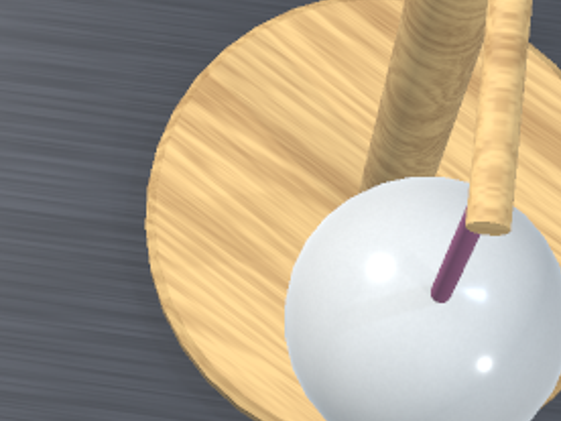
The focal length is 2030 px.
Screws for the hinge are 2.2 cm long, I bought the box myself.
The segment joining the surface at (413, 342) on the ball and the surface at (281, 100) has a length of 26.7 cm.
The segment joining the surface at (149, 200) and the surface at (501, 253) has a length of 25.9 cm.
